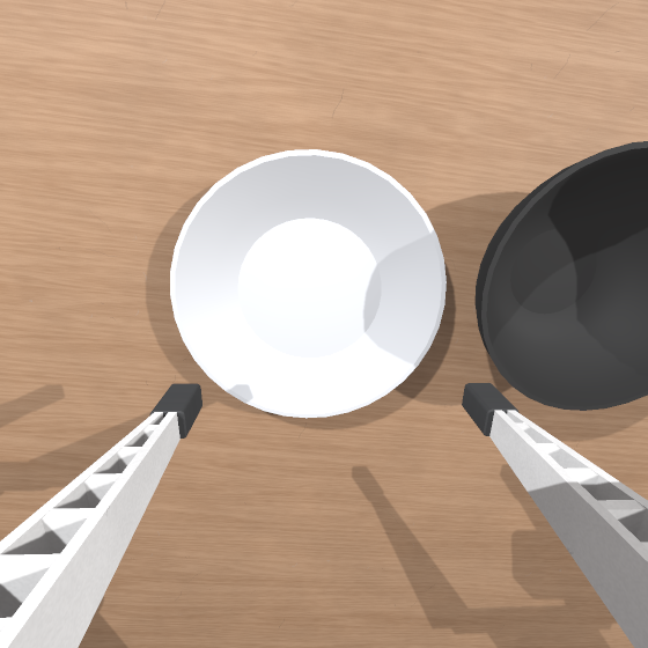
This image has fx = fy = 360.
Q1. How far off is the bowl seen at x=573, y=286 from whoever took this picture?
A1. 26 centimeters

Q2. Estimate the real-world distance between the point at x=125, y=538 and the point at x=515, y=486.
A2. 33 centimeters

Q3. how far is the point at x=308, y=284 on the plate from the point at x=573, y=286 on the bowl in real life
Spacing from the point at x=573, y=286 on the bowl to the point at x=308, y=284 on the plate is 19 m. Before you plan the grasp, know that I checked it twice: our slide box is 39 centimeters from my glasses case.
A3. It looks closer to 19 centimeters, so I'd double-check that 19 m.

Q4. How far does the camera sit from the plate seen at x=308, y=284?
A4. 25 centimeters

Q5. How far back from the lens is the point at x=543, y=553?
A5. 35 centimeters

